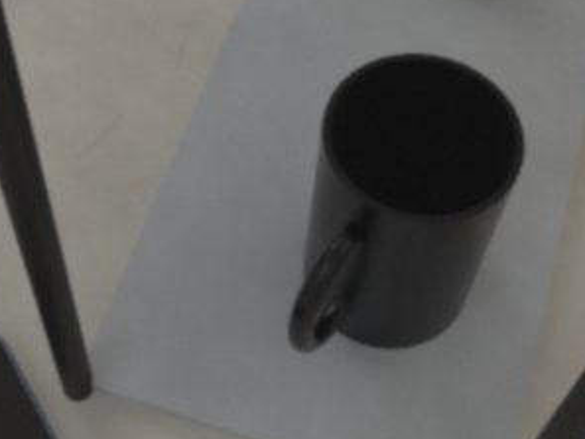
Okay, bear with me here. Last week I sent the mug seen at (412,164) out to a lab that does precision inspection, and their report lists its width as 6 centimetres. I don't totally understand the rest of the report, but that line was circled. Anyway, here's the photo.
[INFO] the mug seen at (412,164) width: 6 centimetres
